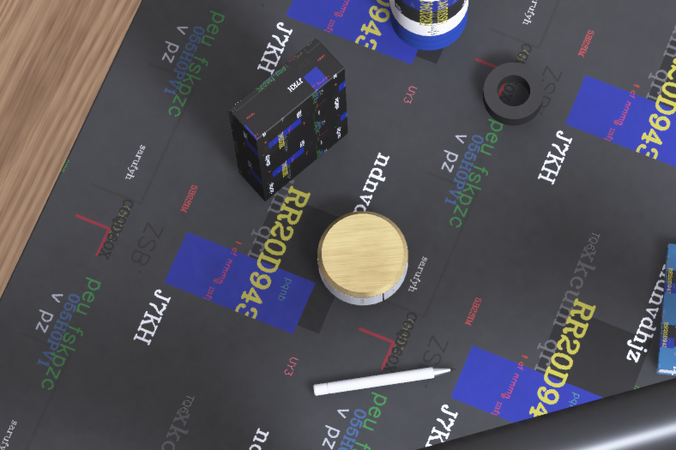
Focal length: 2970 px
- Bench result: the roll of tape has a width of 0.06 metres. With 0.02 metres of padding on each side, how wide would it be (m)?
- 0.1 metres
